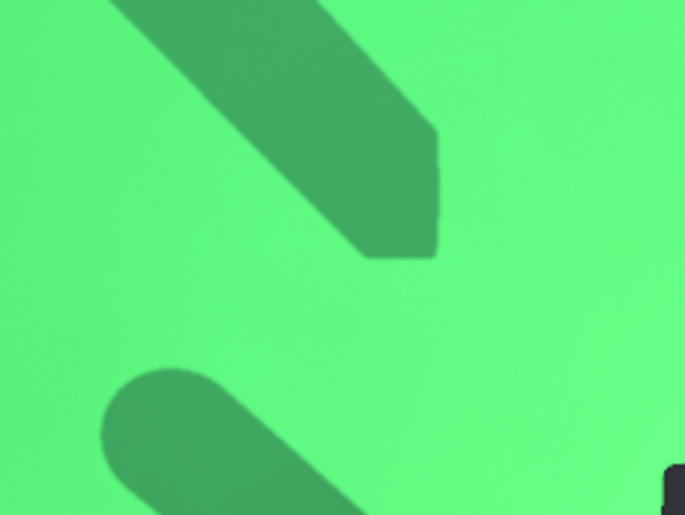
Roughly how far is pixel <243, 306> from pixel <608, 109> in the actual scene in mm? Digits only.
52

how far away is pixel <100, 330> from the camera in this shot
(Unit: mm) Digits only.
134

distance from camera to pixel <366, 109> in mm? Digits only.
128

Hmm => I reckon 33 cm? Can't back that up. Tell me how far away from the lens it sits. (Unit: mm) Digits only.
128

